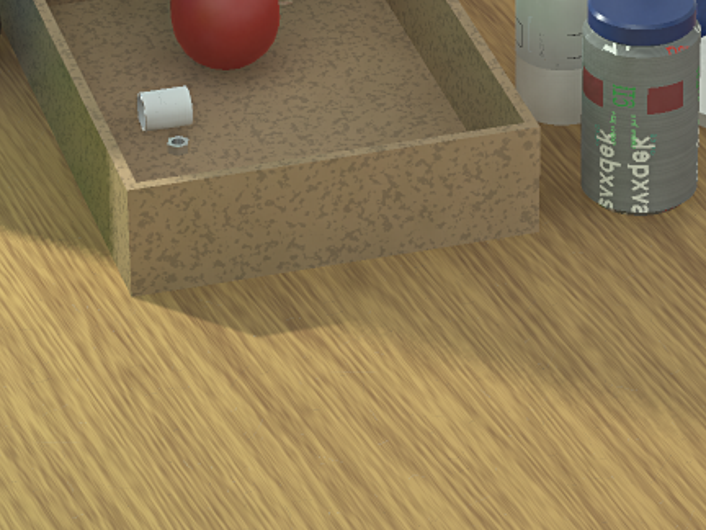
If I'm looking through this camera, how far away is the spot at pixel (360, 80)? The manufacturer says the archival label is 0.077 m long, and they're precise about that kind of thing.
About 3.34 m.
